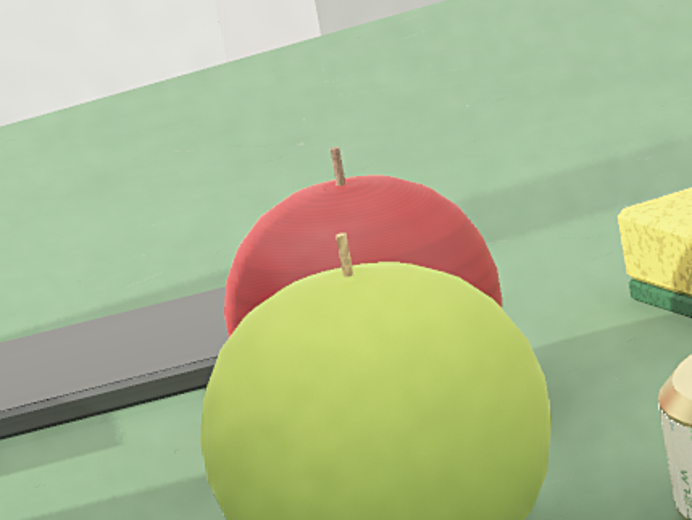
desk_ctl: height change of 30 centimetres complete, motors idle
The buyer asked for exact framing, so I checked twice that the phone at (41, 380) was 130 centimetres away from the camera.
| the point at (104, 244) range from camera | 149 centimetres. |
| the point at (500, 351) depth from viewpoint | 106 centimetres. |
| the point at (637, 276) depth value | 130 centimetres. |
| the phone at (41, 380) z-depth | 130 centimetres. |
